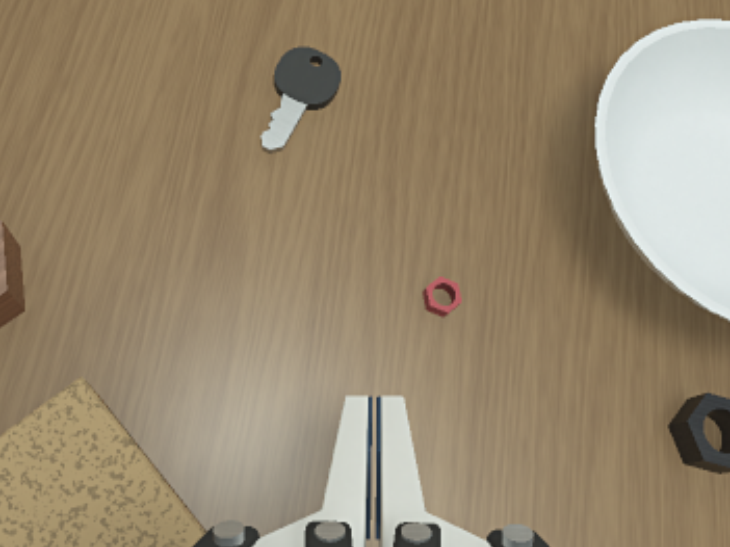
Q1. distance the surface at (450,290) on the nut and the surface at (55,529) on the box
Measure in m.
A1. 0.117 m.

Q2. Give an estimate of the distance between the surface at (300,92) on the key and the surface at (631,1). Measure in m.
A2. 0.133 m.

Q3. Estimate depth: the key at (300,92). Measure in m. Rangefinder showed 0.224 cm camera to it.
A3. That 0.224 cm doesn't fit this picture. I'd estimate 0.224 m.

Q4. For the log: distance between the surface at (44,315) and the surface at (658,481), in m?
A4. 0.174 m.

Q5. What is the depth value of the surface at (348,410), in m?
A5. 0.156 m.

